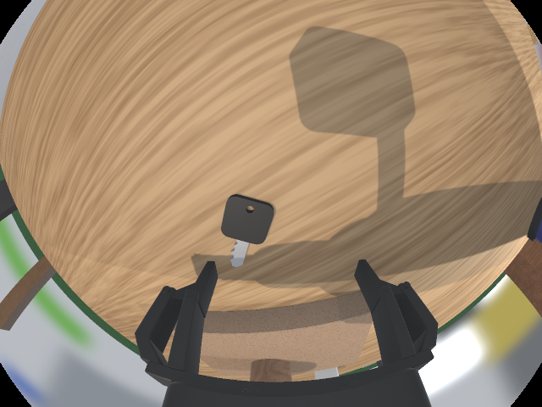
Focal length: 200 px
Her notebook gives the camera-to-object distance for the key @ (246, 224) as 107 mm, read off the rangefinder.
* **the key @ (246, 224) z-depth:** 107 mm
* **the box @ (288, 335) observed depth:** 124 mm
